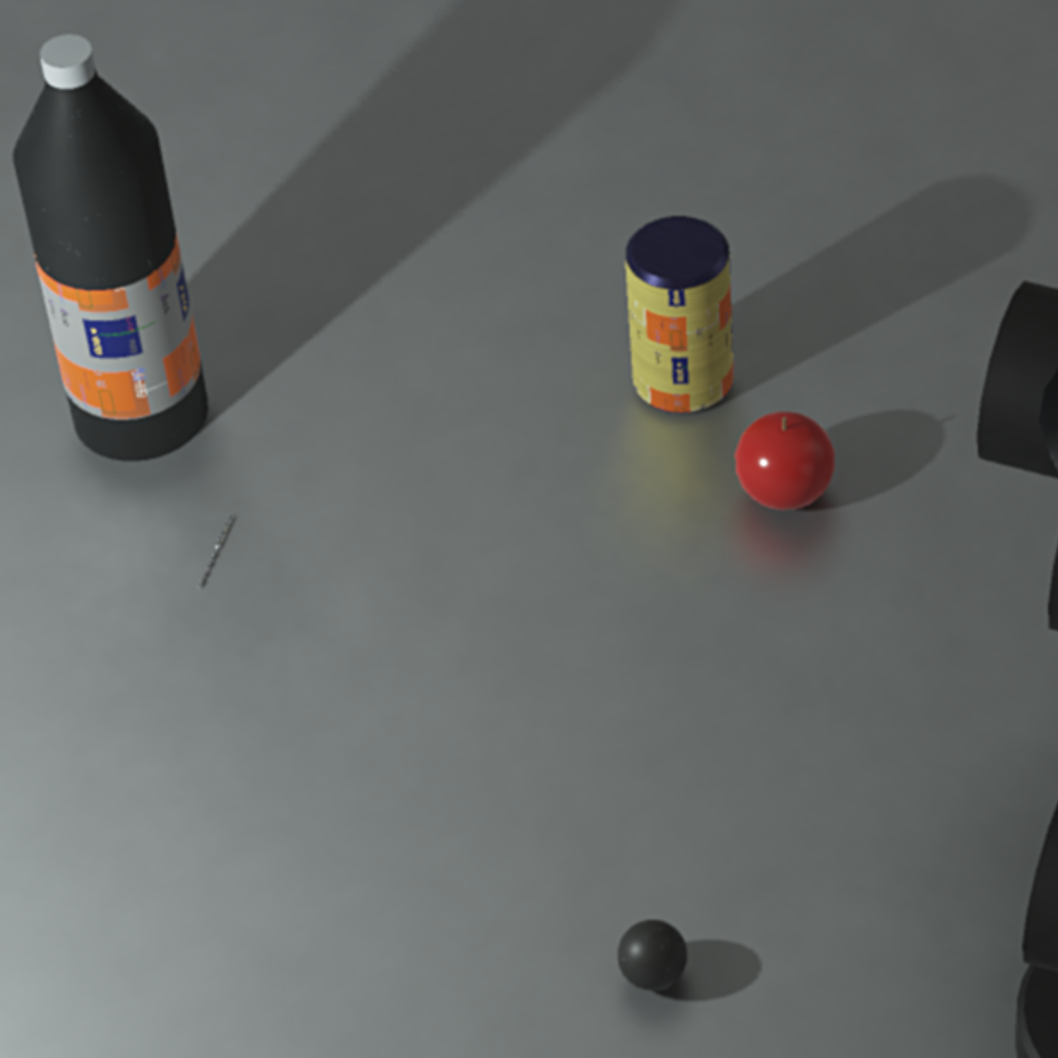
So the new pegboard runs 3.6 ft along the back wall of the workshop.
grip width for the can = 0.2 ft
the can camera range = 7.4 ft
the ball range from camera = 6.6 ft
